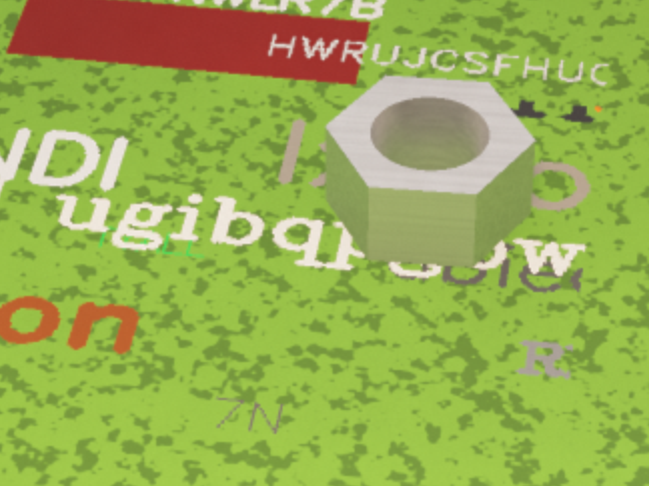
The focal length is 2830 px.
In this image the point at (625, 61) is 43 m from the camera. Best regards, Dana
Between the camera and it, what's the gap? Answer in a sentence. About 43 cm, going by the photo. Is 43 m a typo?
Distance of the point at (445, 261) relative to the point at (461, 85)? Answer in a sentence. They're about 3 cm apart.
